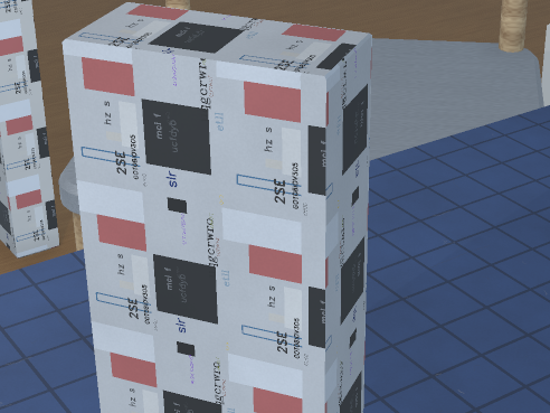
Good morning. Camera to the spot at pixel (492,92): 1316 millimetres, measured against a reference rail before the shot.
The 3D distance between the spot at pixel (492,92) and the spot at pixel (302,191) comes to 967 millimetres.
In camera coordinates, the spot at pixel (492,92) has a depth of 1316 millimetres.
